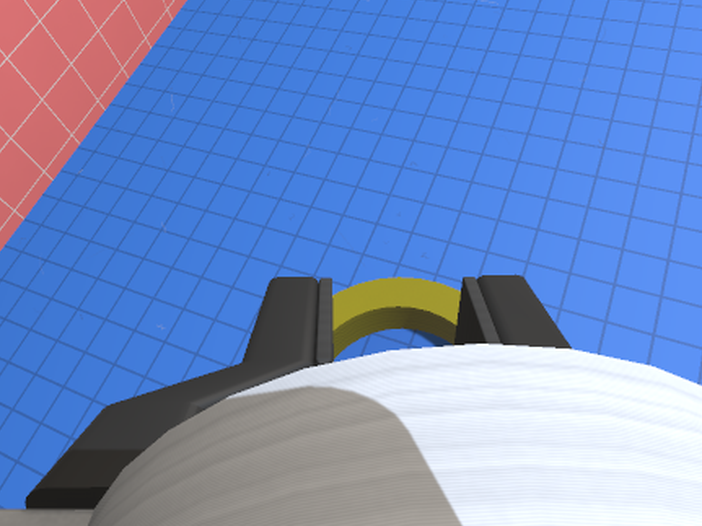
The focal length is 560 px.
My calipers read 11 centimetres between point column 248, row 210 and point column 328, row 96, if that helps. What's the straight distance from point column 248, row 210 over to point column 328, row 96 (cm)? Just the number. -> 11
